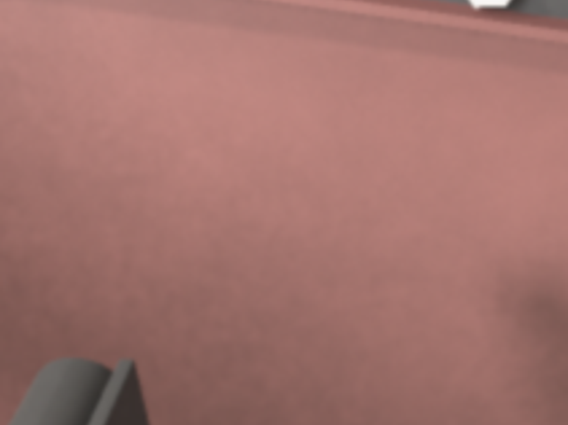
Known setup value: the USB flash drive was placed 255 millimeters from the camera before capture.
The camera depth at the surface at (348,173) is 248 millimeters.
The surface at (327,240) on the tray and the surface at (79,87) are 73 millimeters apart.
